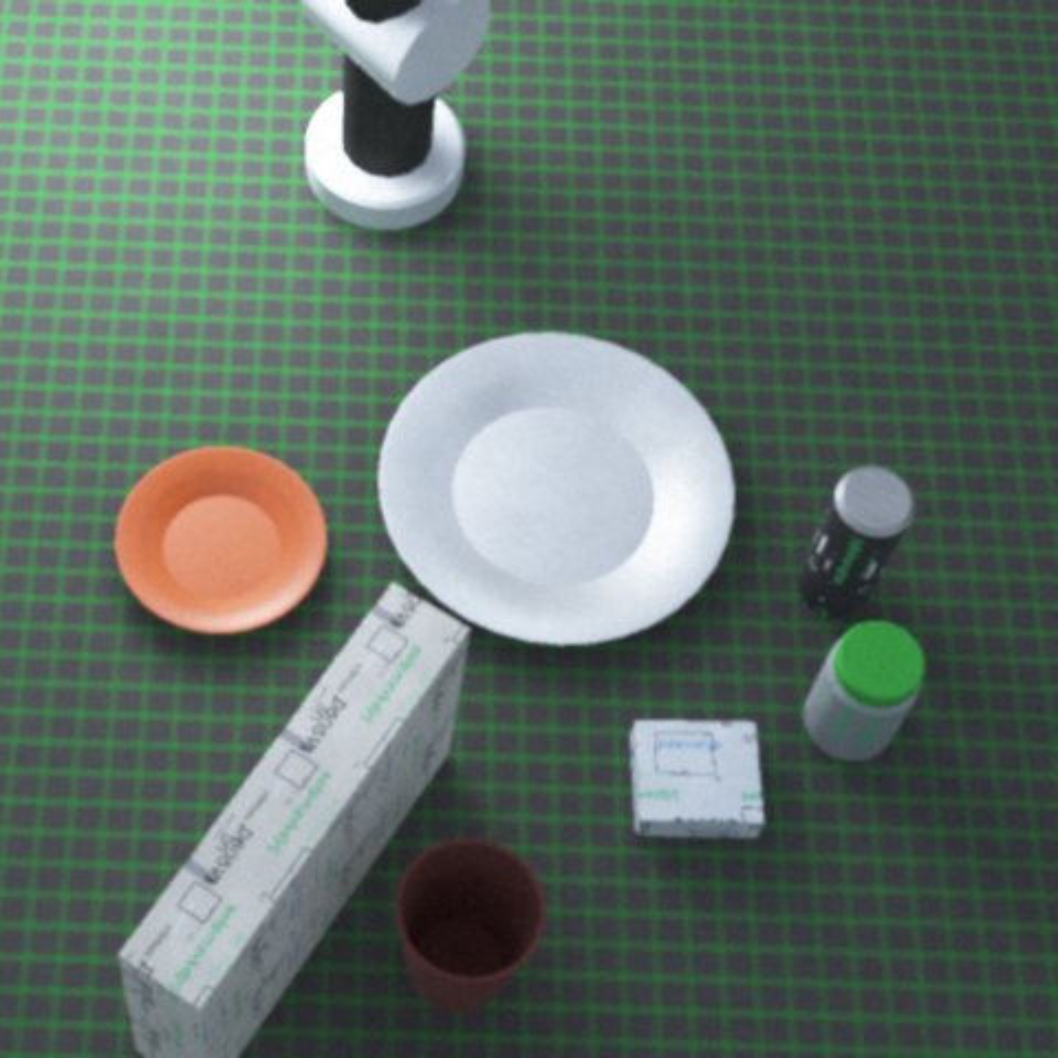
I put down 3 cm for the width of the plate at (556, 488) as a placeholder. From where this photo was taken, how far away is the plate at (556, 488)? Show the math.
Actual span ≈ 25.3 cm
Edge pixels: (380, 488), (732, 488)
Span in the image = 732 - 380 = 352 px
Focal length ≈ 2310 px
Distance from the camera = focal length × actual span / span in the image = 2310 × 25.3 / 352 = 166.0 cm
